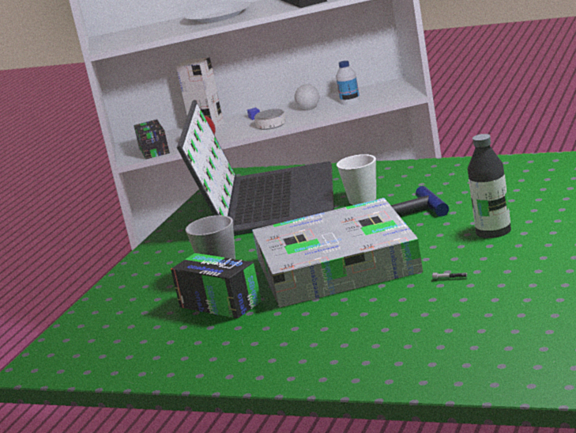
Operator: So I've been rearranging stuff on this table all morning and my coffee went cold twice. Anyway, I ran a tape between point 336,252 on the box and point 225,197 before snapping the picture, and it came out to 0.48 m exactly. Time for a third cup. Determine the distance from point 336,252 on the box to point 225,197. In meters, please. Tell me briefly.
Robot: 0.48 m
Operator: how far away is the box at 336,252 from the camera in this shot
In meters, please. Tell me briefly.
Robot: 1.94 m from the camera.
